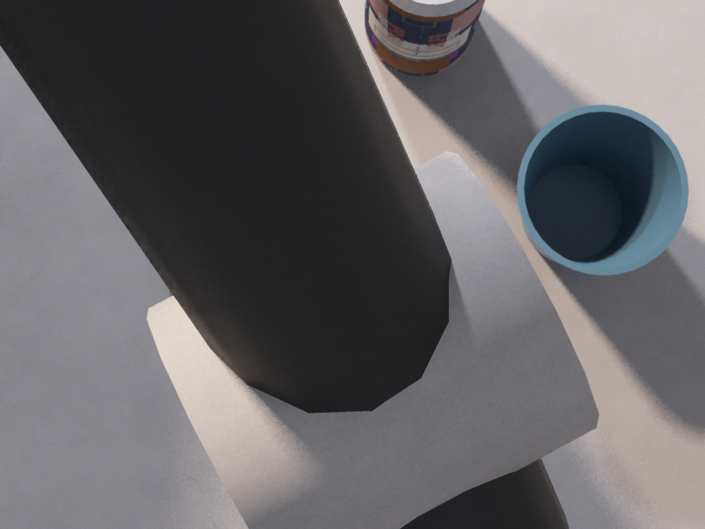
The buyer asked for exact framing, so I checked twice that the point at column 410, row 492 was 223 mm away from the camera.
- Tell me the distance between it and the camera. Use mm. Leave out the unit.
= 223
